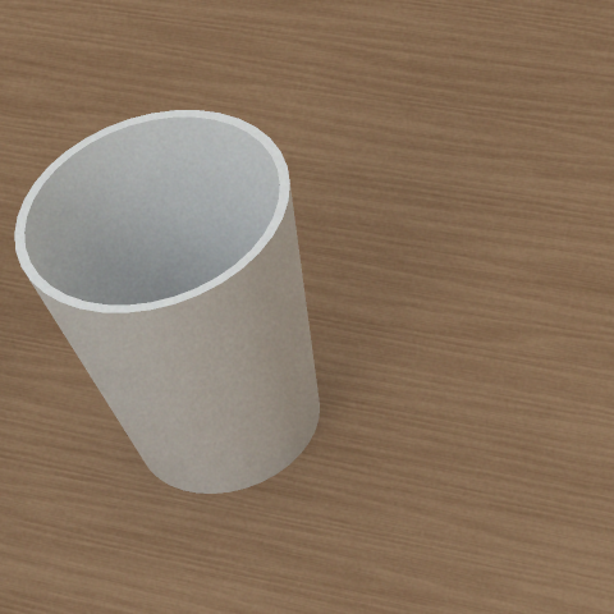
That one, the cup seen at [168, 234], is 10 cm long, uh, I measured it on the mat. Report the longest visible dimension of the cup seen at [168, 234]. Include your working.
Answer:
Real span: about 10.0 cm, as given
There's nothing to calculate: the length is 10.0 cm.
